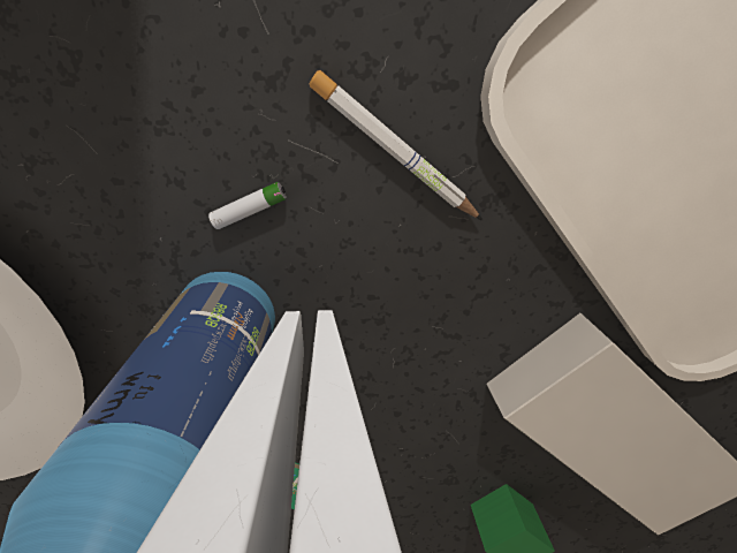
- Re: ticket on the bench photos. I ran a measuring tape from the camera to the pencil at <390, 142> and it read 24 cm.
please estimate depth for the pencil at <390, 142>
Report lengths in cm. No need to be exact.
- 24 cm
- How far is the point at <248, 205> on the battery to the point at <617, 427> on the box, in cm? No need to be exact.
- 32 cm
